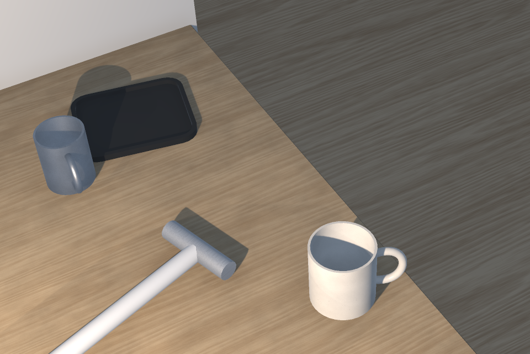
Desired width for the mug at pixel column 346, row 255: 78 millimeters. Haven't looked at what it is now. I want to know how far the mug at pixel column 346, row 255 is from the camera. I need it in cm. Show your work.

Real size ≈ 10.5 cm
Edge pixels: (311, 236), (375, 295)
Size in pixels = √((375 - 311)² + (295 - 236)²) = 87 px
Focal length ≈ 940 px
Depth = focal length · real size / size in pixels = 940 · 10.5 / 87 = 113.4 cm
